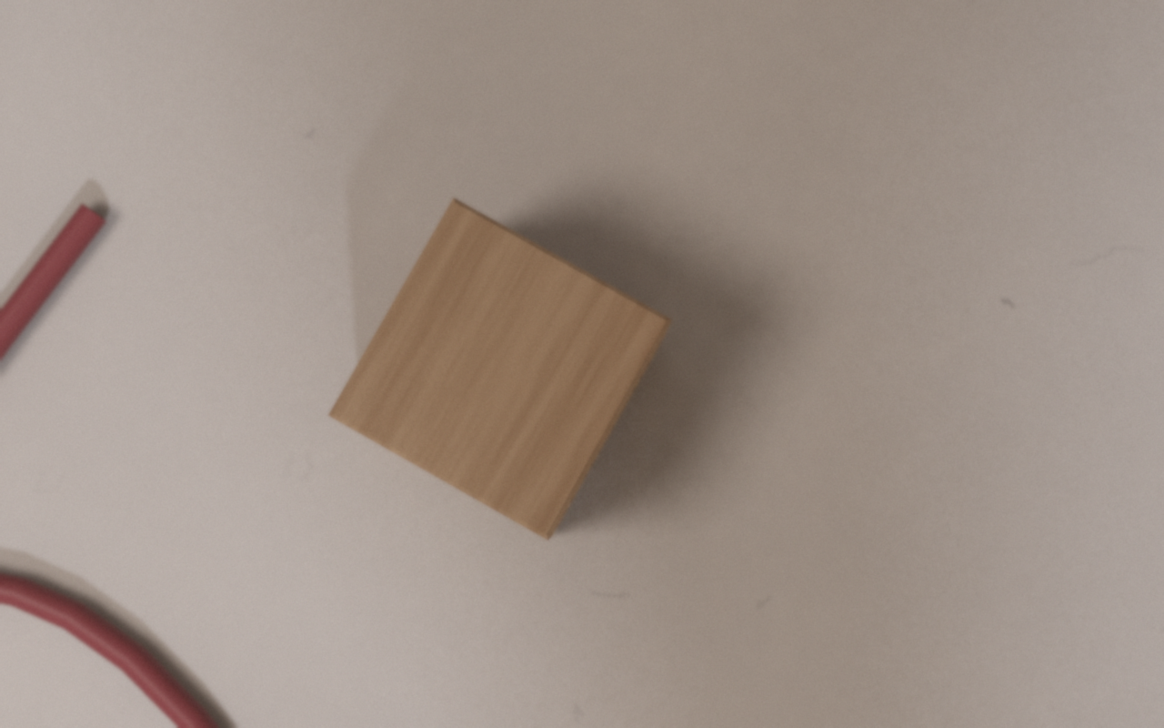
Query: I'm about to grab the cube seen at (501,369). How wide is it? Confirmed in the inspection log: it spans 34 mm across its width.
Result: 34 mm
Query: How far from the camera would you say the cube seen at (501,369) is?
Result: 222 mm
